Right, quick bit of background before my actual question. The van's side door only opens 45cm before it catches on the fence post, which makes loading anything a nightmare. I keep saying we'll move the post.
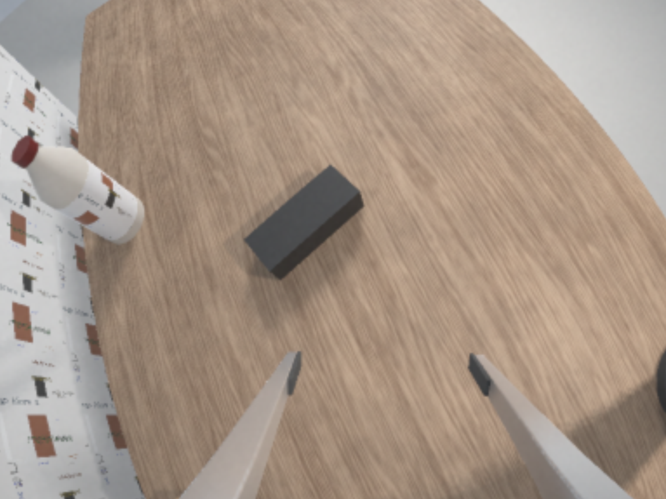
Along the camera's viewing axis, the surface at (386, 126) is 43cm out.
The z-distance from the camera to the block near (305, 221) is 37.2cm.
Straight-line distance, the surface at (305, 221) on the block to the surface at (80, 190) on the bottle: 23.6cm.
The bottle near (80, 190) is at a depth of 34.9cm.
